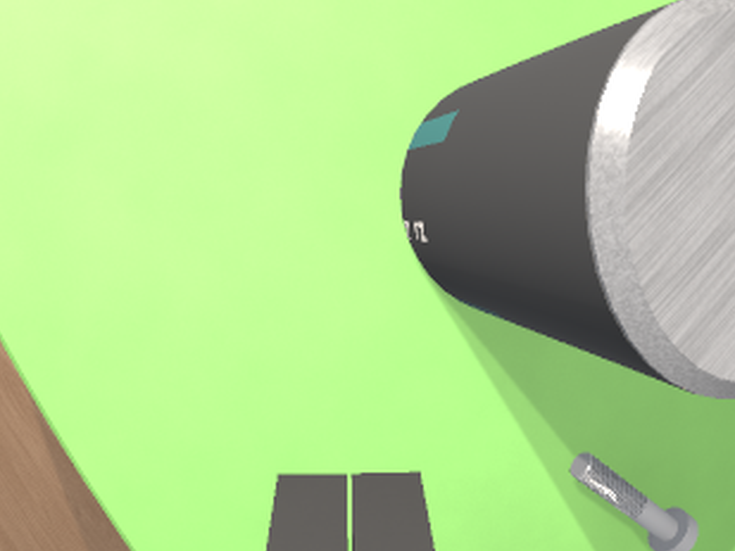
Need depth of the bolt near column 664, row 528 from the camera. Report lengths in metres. 0.226
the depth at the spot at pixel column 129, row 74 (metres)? 0.181
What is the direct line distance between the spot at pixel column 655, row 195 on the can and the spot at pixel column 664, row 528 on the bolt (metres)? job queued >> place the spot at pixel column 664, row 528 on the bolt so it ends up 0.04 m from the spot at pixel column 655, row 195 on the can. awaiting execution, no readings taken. 0.176
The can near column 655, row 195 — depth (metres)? 0.099
